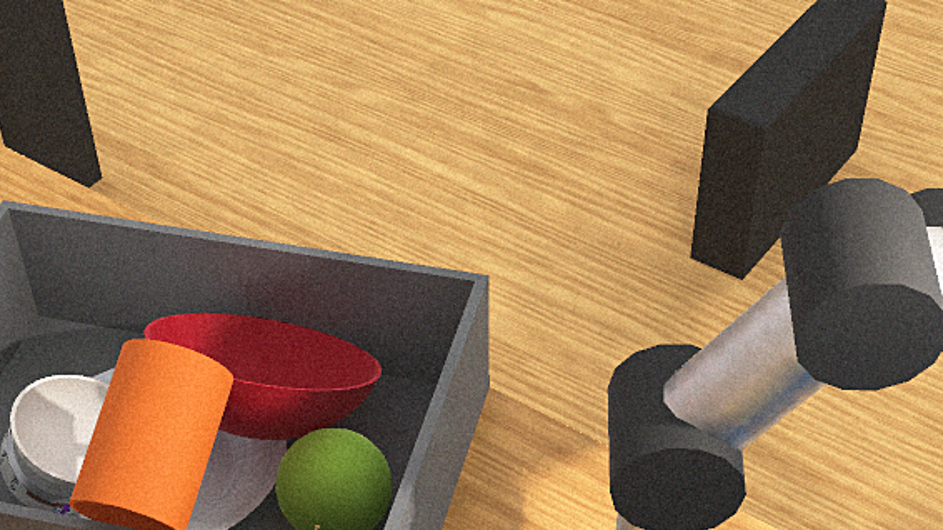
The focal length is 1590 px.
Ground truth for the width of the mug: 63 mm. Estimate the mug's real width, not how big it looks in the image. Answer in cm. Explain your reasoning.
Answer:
True size ≈ 6.3 cm (from the question)
So the width is 6.3 cm.
